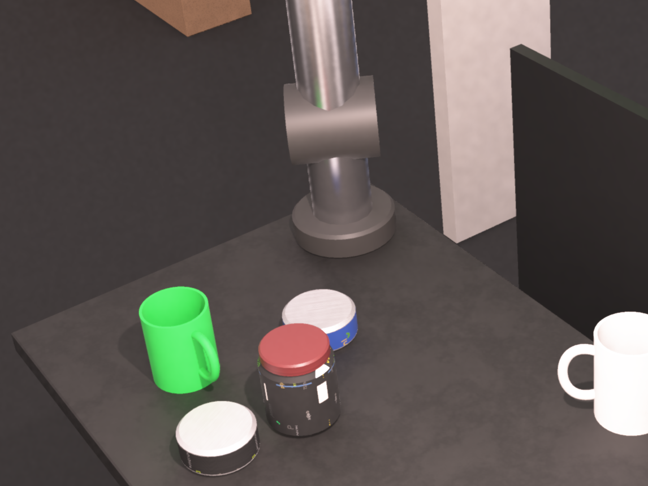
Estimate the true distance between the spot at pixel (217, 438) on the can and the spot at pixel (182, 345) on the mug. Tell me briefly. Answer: Roughly 13cm in a straight line.
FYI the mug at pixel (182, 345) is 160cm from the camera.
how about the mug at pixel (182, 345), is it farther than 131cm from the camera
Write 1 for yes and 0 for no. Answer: 1
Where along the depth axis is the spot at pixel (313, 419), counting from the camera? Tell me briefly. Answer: 154cm.
